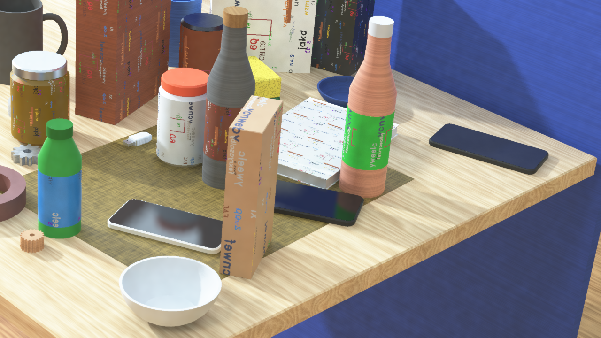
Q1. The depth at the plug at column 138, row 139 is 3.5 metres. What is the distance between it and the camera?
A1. That's 3.5 metres.

